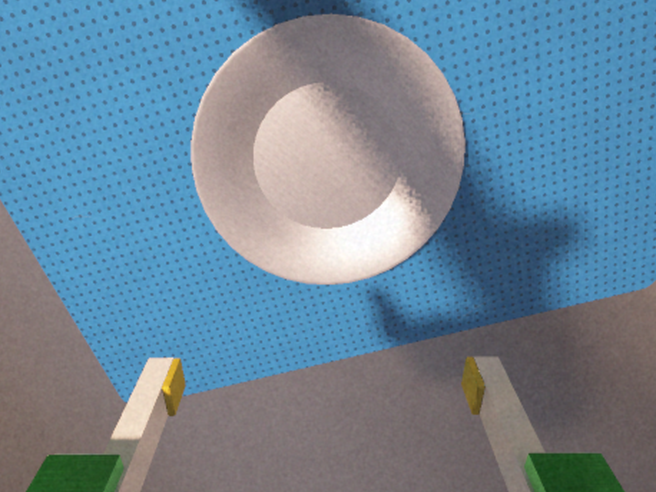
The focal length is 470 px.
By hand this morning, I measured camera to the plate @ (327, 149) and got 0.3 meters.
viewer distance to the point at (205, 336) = 0.36 meters.
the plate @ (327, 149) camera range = 0.3 meters.
